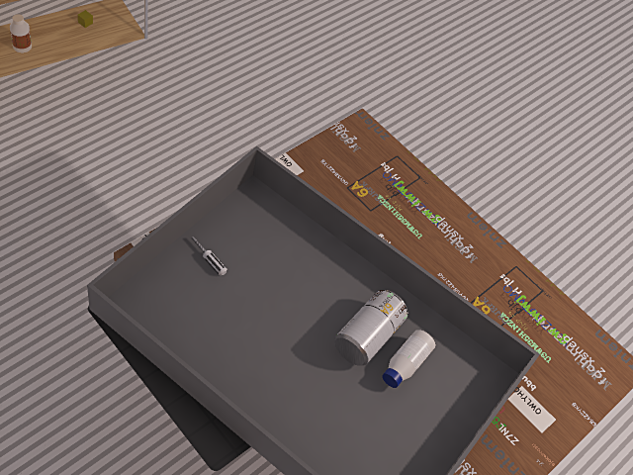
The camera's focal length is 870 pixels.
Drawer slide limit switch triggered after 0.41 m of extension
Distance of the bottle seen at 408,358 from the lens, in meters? 1.38 m
